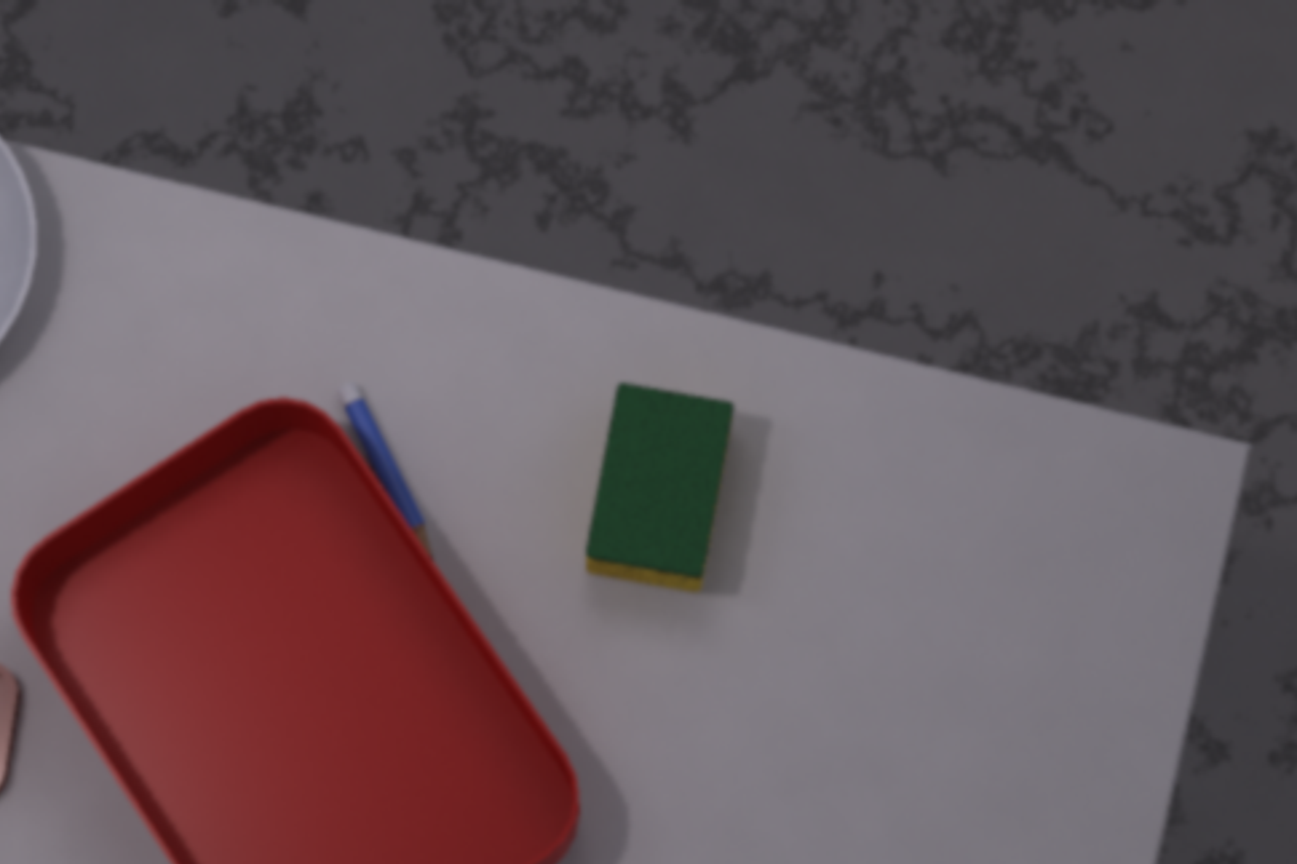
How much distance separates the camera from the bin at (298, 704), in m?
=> about 1.64 m
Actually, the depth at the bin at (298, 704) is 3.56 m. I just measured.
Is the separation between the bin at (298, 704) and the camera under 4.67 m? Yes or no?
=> yes
